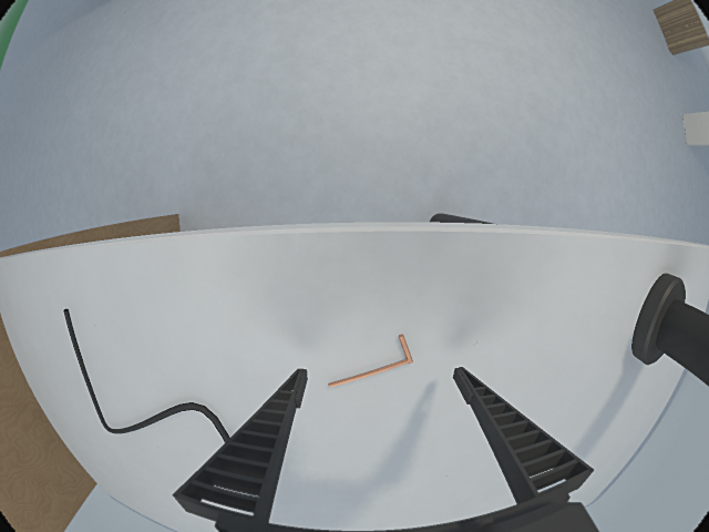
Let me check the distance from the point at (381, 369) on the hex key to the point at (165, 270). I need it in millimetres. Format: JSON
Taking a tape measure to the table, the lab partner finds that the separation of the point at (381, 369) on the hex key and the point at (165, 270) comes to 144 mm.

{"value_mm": 144}

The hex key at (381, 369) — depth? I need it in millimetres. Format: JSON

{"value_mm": 147}

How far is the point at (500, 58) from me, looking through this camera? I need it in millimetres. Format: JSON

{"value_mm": 759}

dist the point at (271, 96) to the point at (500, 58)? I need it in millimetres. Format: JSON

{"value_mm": 944}

